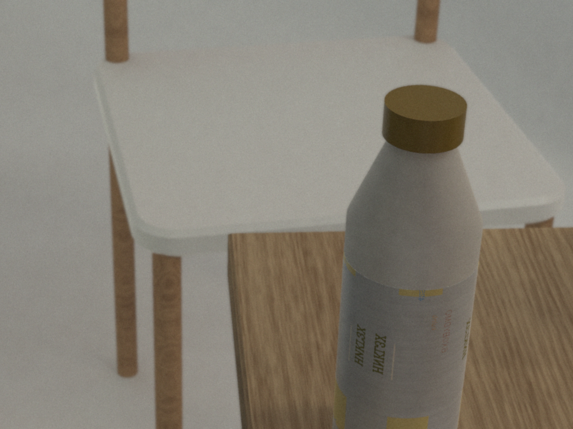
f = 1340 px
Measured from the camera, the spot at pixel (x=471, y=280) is 50.6 cm away.
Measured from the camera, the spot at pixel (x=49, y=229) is 211.4 cm away.
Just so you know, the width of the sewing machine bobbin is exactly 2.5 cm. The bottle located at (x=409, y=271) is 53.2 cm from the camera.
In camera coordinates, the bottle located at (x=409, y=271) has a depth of 53.2 cm.
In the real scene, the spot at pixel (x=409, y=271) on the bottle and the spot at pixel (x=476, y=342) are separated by 16.3 cm, point to point.
